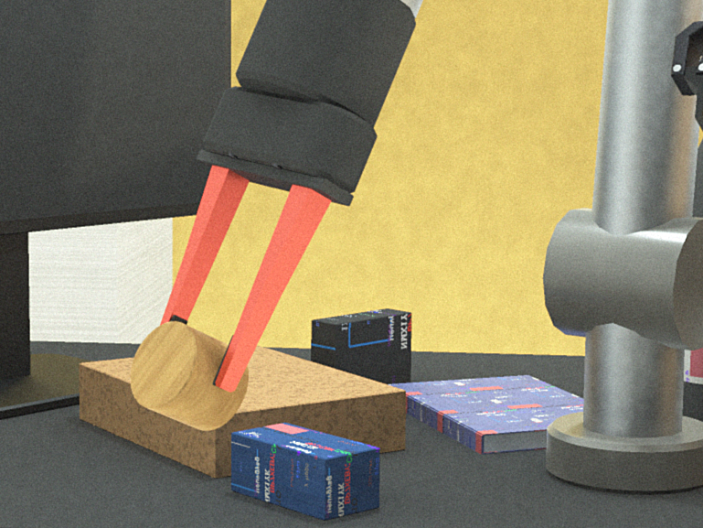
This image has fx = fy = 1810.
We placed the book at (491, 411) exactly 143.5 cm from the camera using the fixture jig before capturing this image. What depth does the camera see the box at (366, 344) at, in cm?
Around 154.7 cm.

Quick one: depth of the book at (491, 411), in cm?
143.5 cm.

